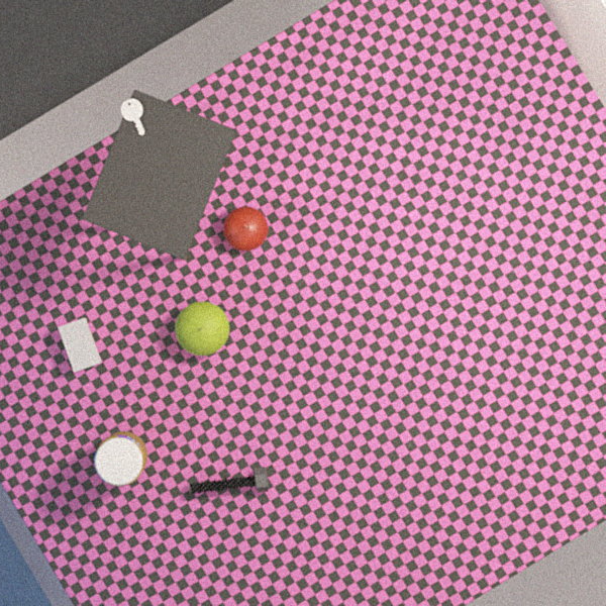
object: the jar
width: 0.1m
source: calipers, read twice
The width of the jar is 0.1m.
